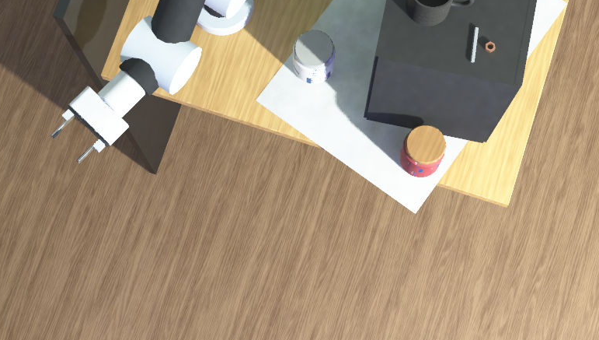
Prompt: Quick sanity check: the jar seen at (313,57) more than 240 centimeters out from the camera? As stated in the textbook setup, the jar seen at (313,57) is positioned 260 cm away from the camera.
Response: yes

